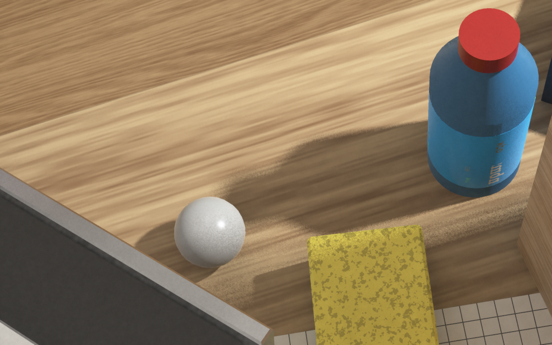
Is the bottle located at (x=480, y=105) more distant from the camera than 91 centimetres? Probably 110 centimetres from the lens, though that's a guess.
nope
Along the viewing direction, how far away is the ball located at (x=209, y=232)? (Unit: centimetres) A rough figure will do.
60
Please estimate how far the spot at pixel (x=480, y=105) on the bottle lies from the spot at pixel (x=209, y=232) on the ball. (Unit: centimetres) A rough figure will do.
17
